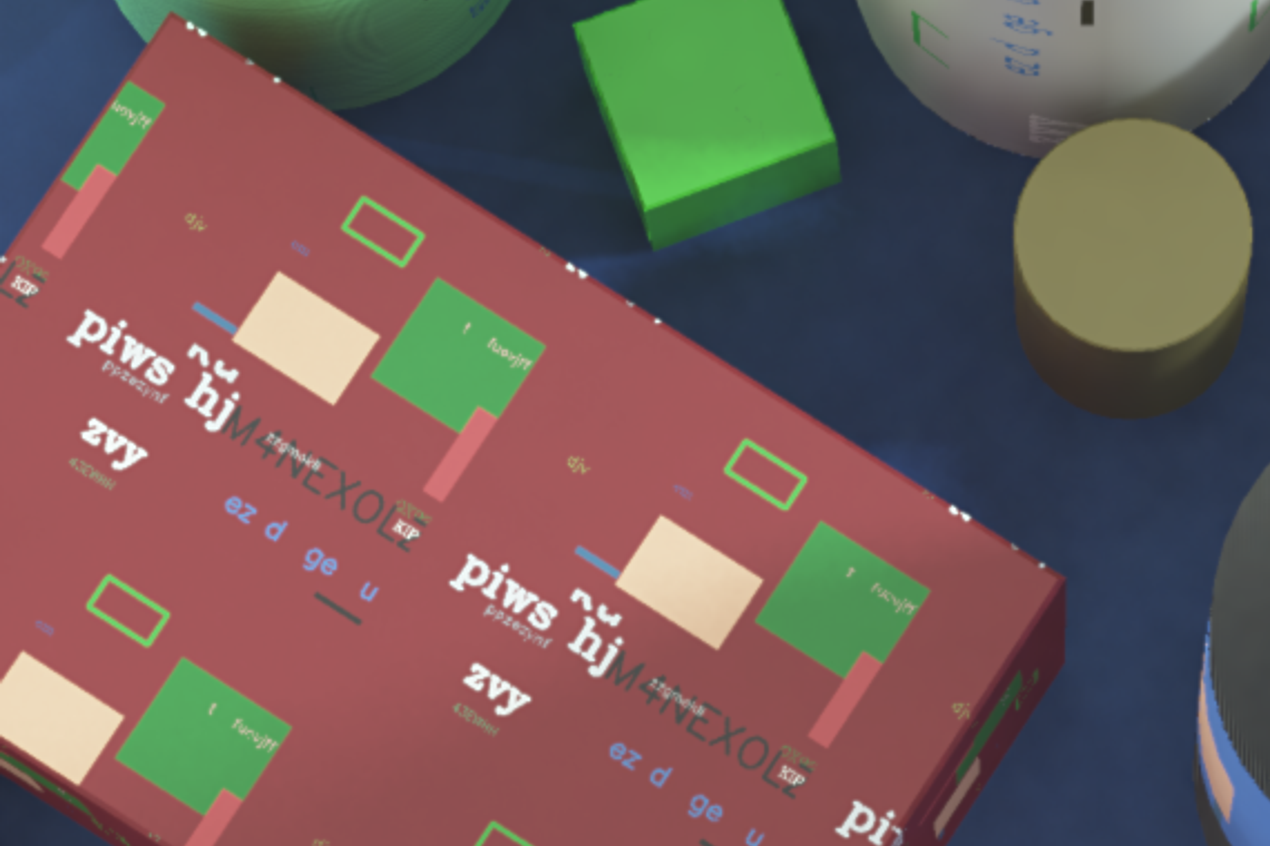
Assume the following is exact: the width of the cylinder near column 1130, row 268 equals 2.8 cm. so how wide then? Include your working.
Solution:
True span ≈ 2.8 cm (given)
There's nothing to calculate: the width is 2.8 cm.
